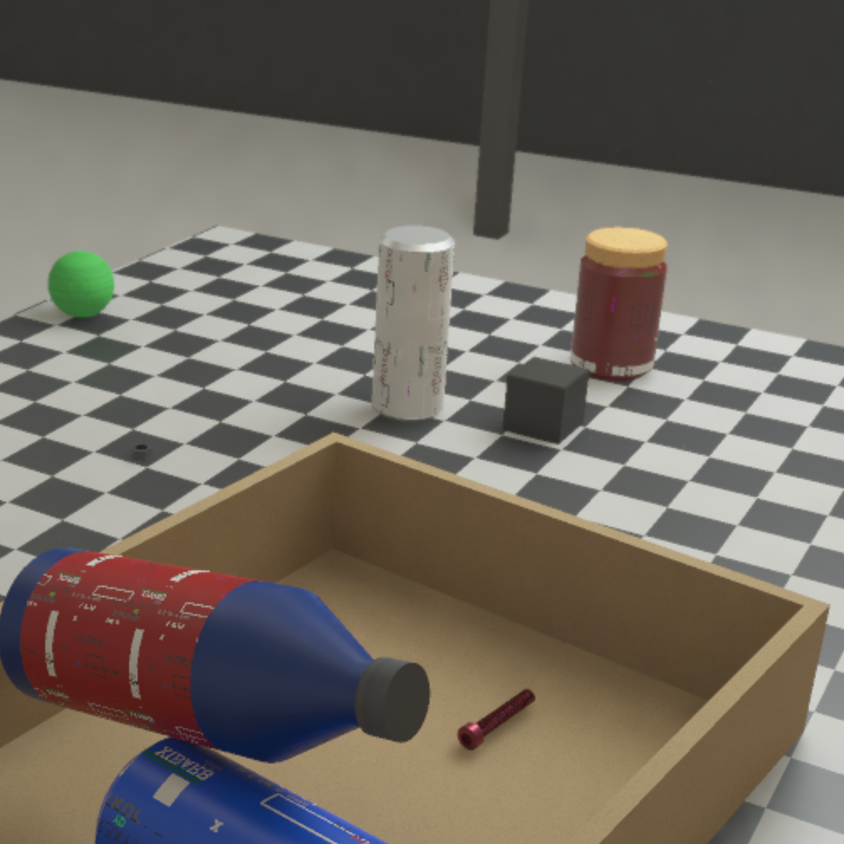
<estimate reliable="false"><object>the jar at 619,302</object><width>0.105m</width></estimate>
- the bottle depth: 0.565m.
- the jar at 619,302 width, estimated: 0.064m.
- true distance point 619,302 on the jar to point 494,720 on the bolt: 0.489m.
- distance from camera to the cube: 1.031m.
